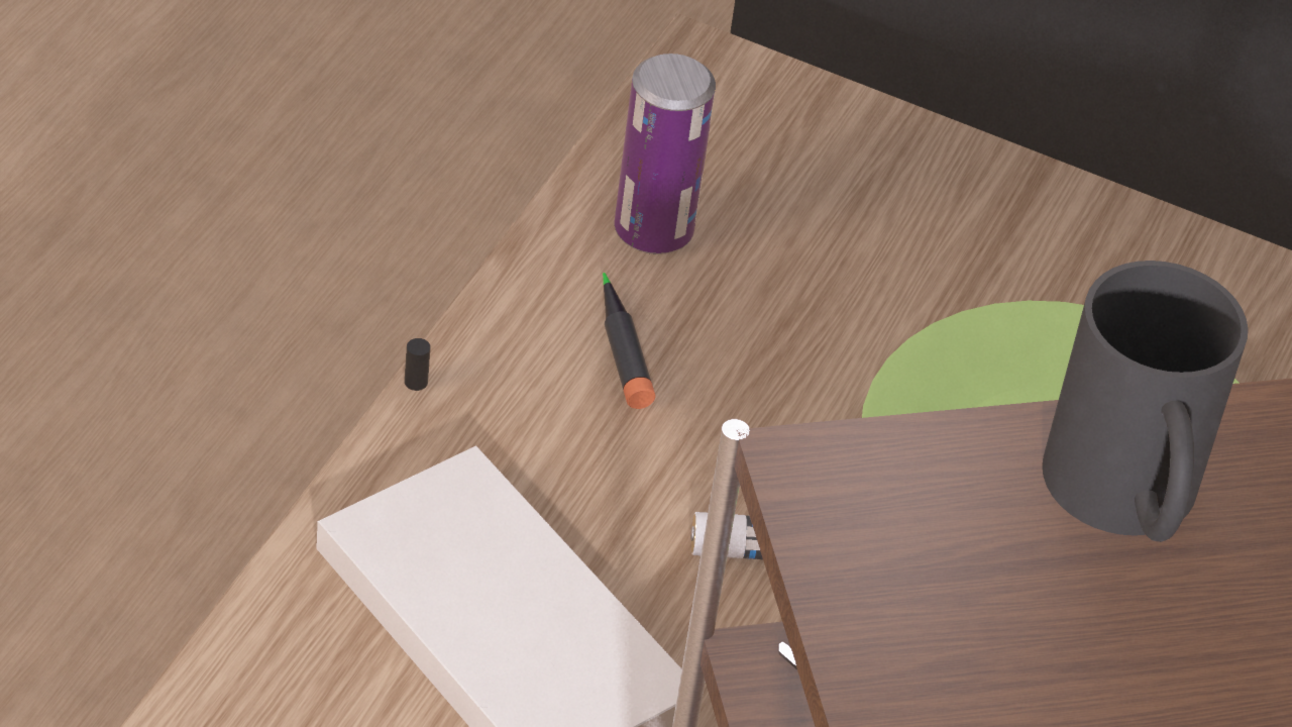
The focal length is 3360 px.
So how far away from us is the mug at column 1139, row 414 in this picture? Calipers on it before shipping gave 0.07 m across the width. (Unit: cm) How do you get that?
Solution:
True size ~ 7.0 cm (given)
Endpoints: (1066, 373), (1219, 422)
Apparent size = sqrt((1219 - 1066)**2 + (422 - 373)**2) = 161 px
Distance from the camera = focal length * true size / apparent size = 3360 * 7.0 / 161 = 146.1 cm
